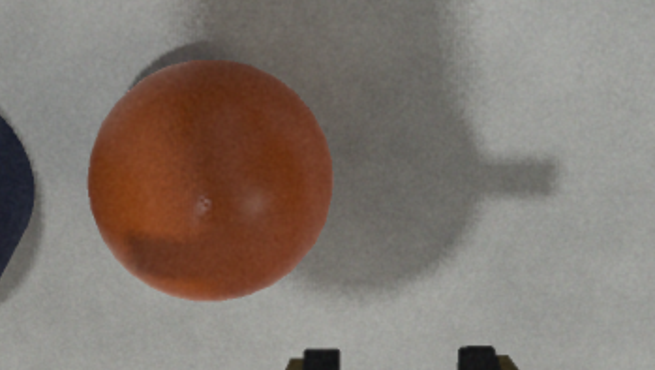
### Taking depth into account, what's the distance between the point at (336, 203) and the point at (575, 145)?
66 mm

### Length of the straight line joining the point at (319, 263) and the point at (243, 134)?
74 mm

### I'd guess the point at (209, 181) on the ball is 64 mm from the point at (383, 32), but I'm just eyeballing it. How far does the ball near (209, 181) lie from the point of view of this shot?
166 mm

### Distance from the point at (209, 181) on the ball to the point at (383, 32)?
68 mm

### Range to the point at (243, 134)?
170 mm

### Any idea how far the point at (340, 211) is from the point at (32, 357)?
106 mm

